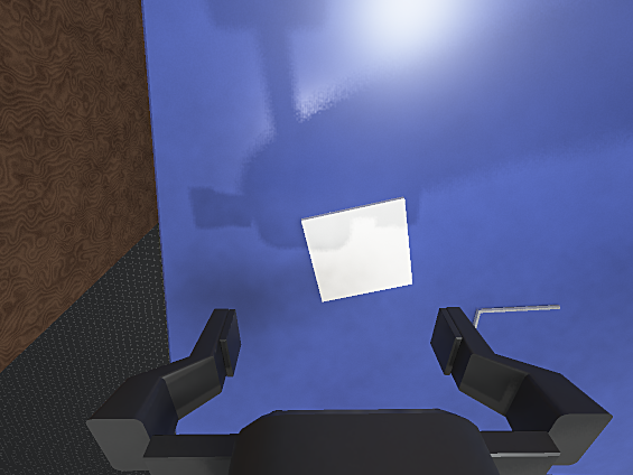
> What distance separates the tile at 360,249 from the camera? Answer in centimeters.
20.7 centimeters
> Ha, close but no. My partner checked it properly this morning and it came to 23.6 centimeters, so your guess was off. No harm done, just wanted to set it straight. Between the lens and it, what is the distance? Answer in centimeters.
23.6 centimeters
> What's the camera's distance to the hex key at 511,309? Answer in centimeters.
27 centimeters
